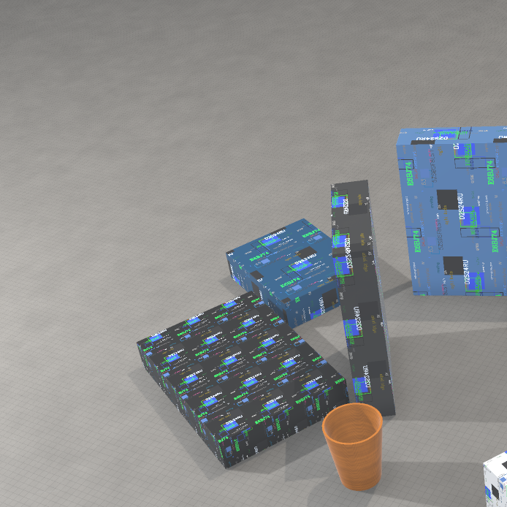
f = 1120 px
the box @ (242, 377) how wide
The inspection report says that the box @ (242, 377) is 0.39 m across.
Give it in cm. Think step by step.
True size ≈ 39.0 cm (given)
Answer: 39.0 cm
